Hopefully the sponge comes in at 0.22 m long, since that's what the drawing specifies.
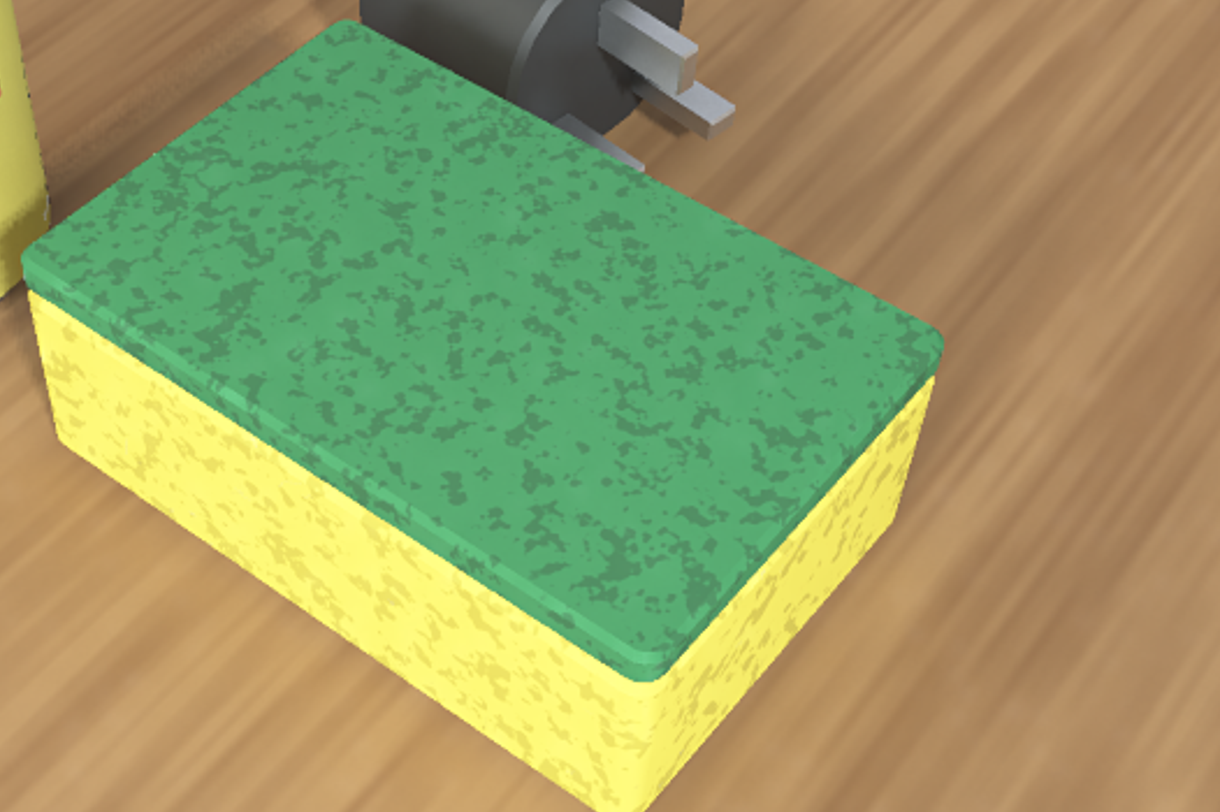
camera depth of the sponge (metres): 0.257
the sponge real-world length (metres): 0.112
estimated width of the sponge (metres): 0.078
